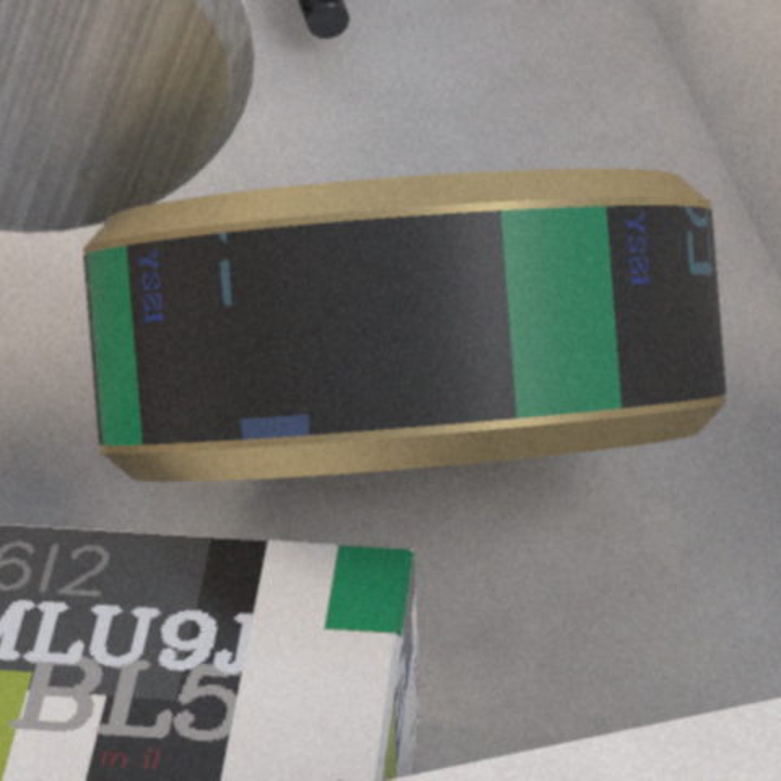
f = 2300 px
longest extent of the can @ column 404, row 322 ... 0.081 m.
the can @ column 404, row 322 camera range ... 0.272 m.
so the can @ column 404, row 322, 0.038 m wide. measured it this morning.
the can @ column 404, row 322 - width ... 0.038 m.
